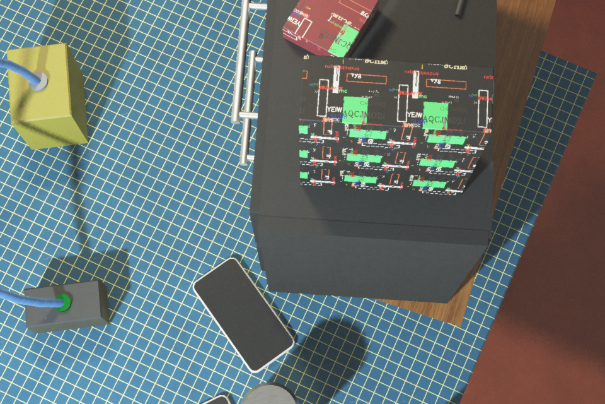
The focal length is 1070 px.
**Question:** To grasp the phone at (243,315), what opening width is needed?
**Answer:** 7.2 cm

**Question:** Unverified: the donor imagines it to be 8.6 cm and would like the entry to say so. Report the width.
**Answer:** 7.2 cm

